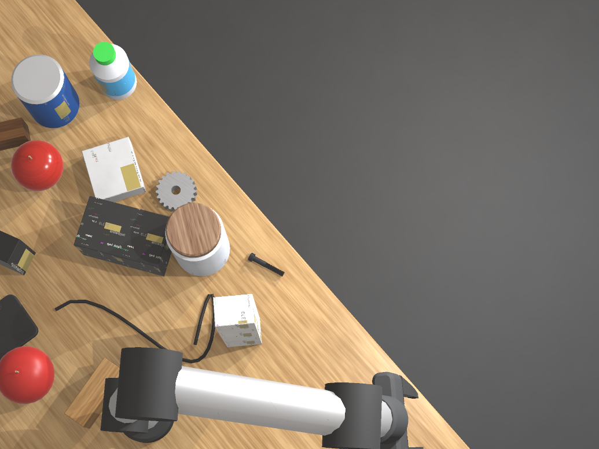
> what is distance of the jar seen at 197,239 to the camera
1.393m
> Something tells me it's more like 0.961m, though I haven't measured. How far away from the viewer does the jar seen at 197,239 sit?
1.393m
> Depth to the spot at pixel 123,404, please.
0.954m
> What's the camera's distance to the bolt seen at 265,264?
1.505m
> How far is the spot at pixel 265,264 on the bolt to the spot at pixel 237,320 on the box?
0.219m
